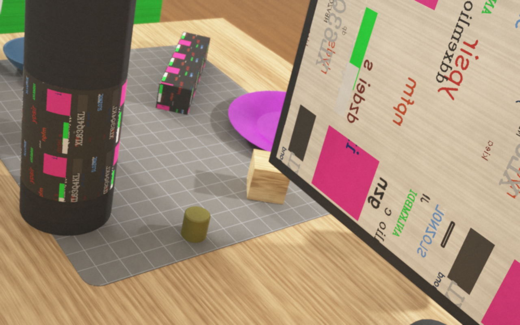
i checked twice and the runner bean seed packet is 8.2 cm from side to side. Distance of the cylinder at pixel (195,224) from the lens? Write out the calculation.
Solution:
Physical span ≈ 2.5 cm
Edges: (183, 222), (208, 227)
Span in the image = √((208 − 183)² + (227 − 222)²) = 25 px
Focal length ≈ 660 px
Depth = focal length × physical span / span in the image = 660 × 2.5 / 25 = 66.0 cm
